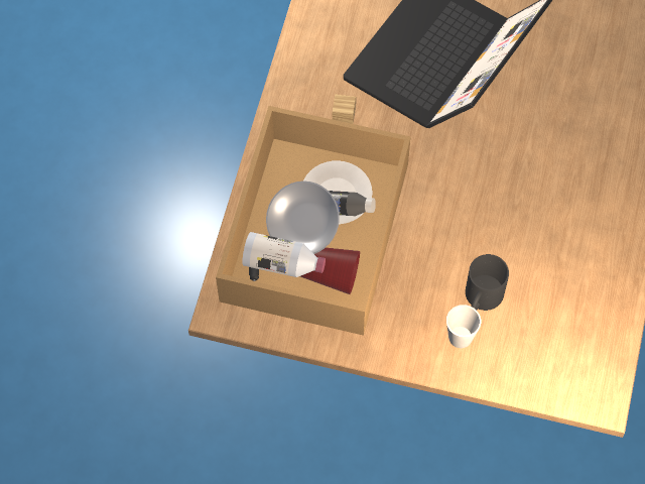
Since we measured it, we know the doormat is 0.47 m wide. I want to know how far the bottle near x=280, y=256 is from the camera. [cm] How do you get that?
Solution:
True span: about 15.9 cm
Opposite edges: (244, 248), (324, 265)
Span in pixels = sqrt((324 - 244)^2 + (265 - 248)^2) = 82 px
Focal length: about 1620 px
Depth = focal length * true span / span in pixels = 1620 * 15.9 / 82 = 314.1 cm
